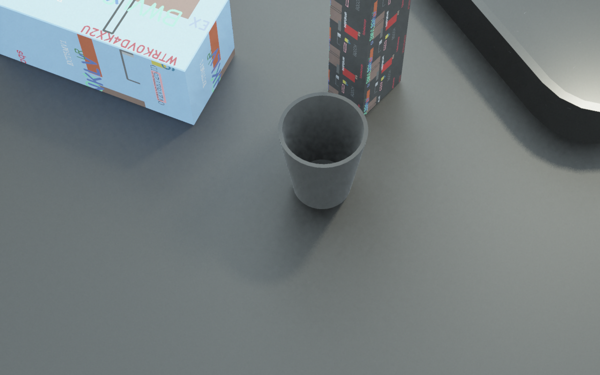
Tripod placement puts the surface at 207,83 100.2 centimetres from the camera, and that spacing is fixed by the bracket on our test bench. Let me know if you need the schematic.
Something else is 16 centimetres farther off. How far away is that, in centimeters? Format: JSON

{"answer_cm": 116.2}

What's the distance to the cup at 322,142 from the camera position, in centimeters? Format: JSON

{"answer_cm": 96.1}

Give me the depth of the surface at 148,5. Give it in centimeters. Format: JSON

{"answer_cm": 96.9}

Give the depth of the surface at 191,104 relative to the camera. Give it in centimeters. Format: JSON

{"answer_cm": 98}

